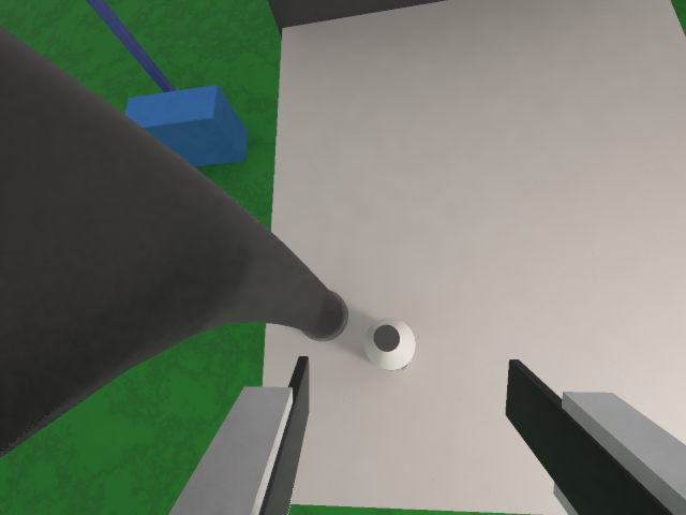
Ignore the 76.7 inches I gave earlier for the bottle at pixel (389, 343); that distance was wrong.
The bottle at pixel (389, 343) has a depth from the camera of 16.4 inches.
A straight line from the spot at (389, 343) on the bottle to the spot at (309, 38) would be 30.5 inches long.
